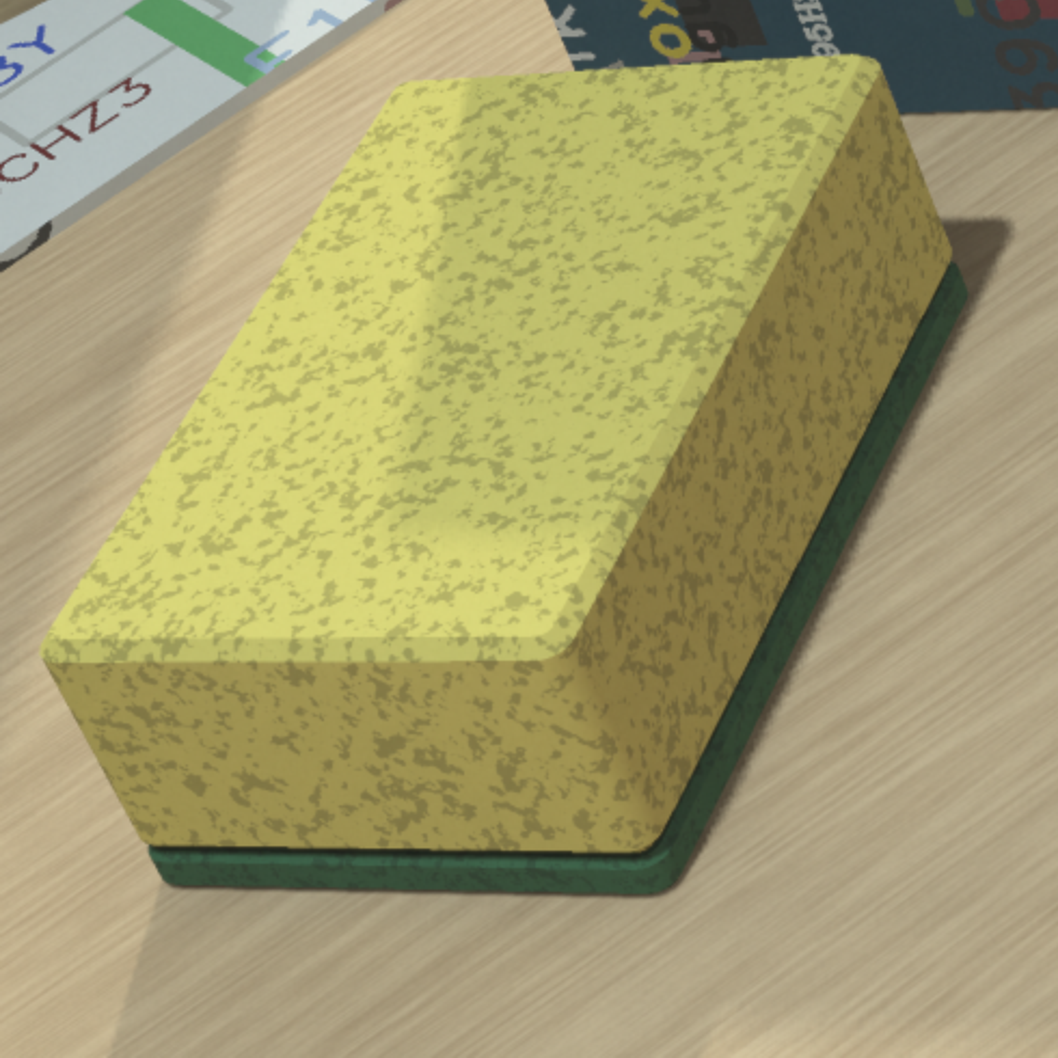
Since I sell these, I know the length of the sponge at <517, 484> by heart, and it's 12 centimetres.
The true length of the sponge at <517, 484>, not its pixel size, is 12 centimetres.
